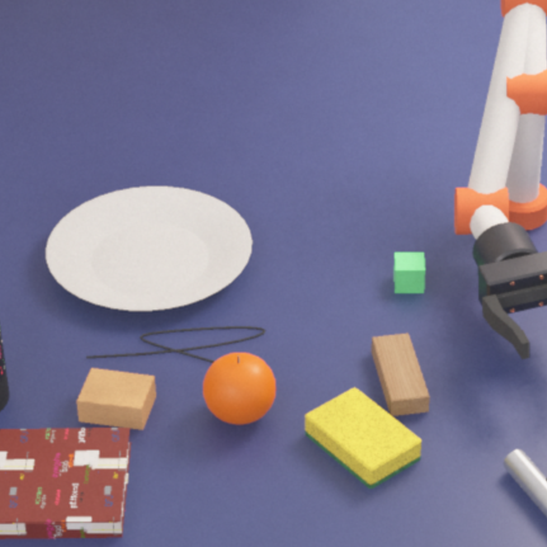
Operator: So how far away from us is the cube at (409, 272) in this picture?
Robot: About 2.18 metres
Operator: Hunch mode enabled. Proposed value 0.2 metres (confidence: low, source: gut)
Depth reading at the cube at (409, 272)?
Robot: About 2.18 metres
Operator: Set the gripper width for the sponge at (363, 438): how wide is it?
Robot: About 0.08 metres
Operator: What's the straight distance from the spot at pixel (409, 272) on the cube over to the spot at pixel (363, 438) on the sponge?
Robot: About 0.29 metres
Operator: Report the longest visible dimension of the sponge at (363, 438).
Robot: About 0.12 metres
